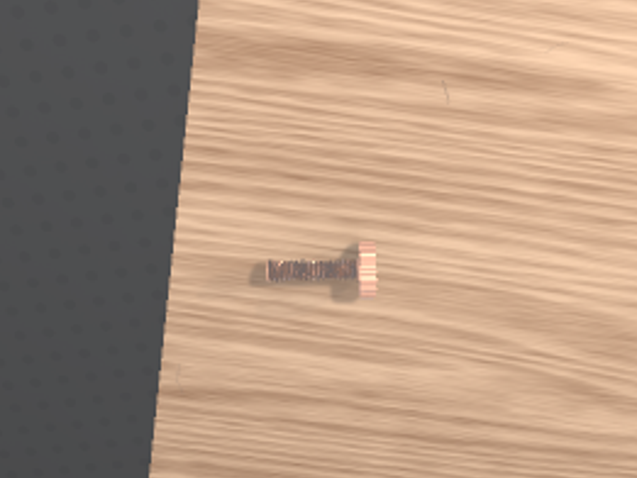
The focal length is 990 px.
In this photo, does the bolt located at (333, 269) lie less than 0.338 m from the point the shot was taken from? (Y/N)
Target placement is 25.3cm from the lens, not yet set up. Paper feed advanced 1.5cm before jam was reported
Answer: Y
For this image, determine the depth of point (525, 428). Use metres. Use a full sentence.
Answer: Relative to the camera, point (525, 428) sits at a depth of 0.287 m.
